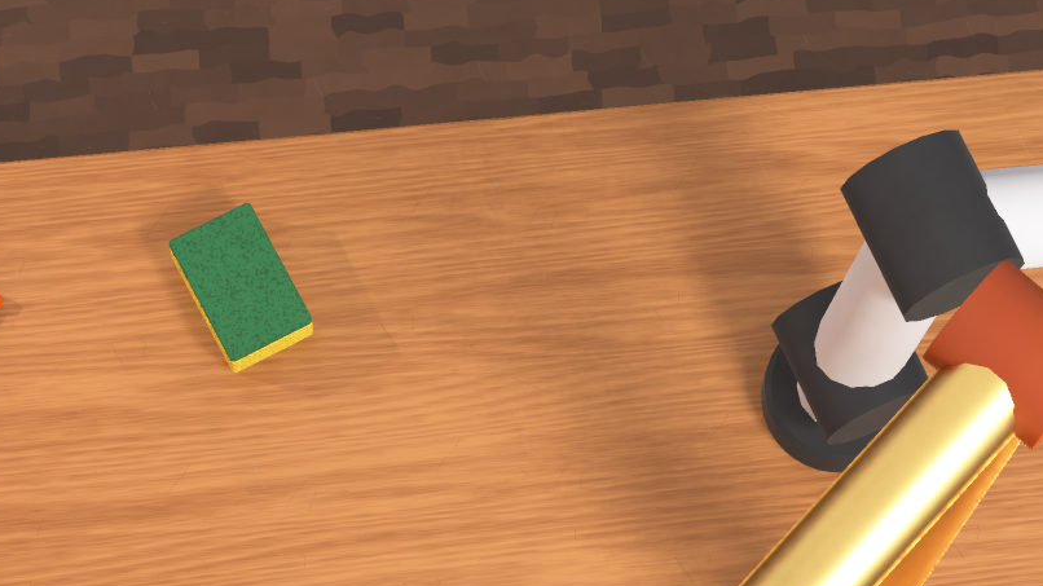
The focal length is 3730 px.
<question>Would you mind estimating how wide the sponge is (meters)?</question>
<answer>approx. 0.06 m</answer>
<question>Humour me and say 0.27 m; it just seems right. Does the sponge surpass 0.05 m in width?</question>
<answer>yes</answer>
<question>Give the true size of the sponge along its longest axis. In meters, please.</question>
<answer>approx. 0.1 m</answer>
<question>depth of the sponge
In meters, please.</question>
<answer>approx. 2.44 m</answer>
